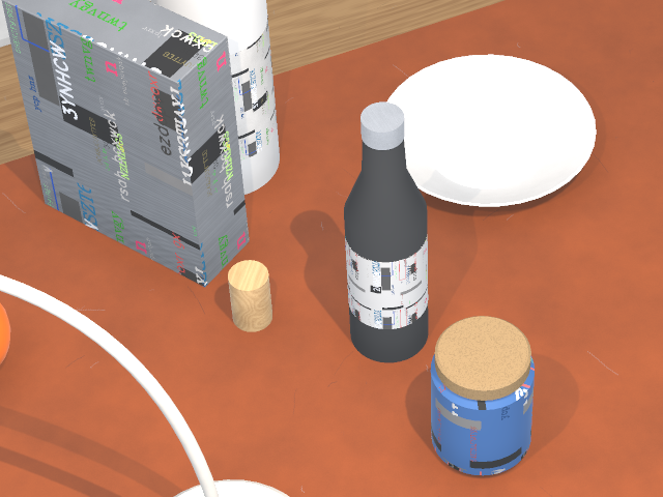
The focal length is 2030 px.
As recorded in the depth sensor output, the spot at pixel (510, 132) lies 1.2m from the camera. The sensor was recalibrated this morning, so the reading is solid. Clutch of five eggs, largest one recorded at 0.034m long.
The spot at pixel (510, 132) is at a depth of 1.2m.
